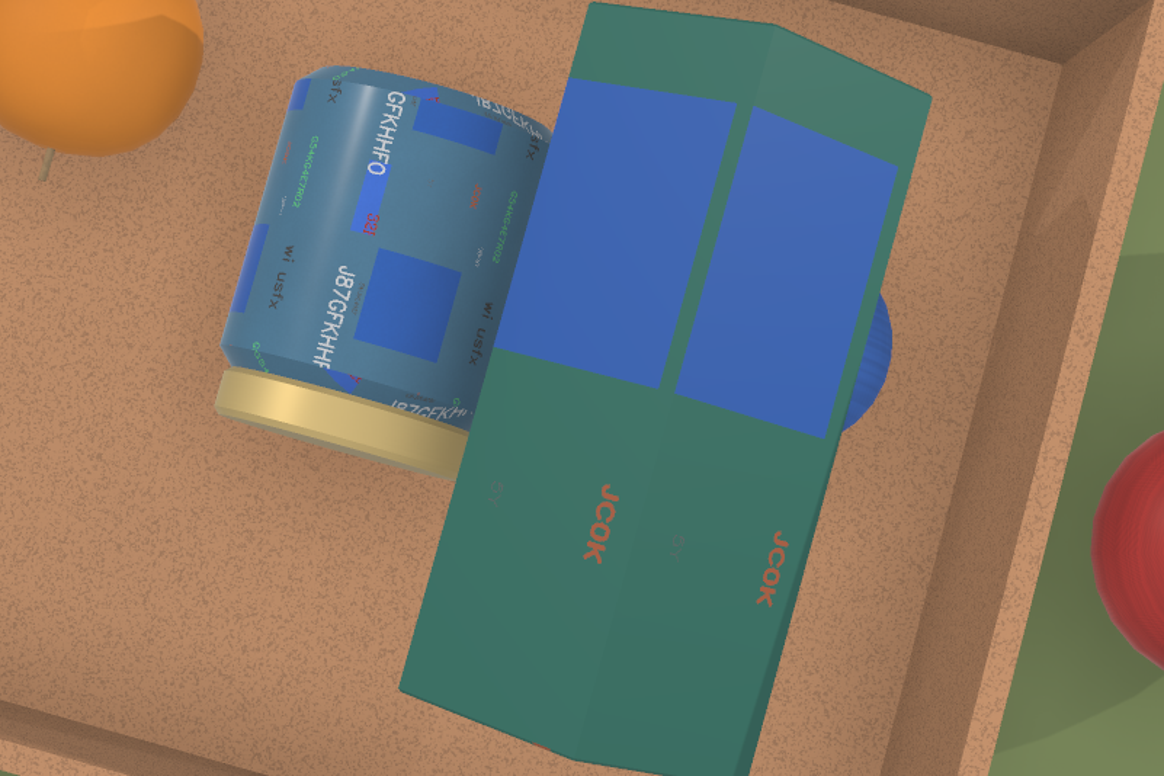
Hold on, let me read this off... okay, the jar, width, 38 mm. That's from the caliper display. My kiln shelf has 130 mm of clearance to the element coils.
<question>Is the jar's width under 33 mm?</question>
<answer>no</answer>
